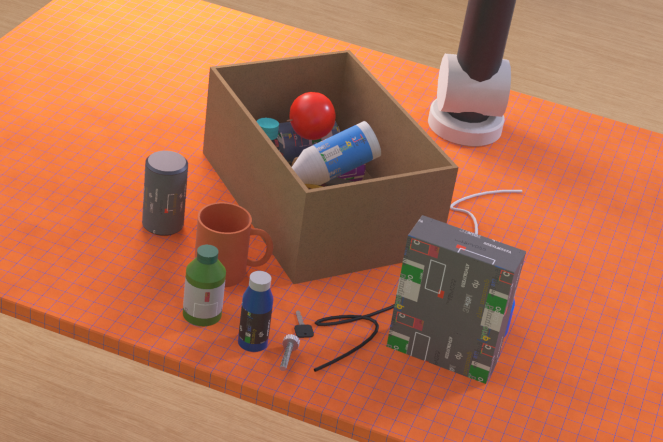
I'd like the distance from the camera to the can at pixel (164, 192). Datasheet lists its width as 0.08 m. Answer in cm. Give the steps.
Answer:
Real span ~ 8.0 cm (from the question)
Endpoints: (143, 192), (185, 194)
Span in the image = sqrt((185 - 143)**2 + (194 - 192)**2) = 42 px
Focal length ~ 1360 px
Distance = focal length * real span / span in the image = 1360 * 8.0 / 42 = 259.0 cm
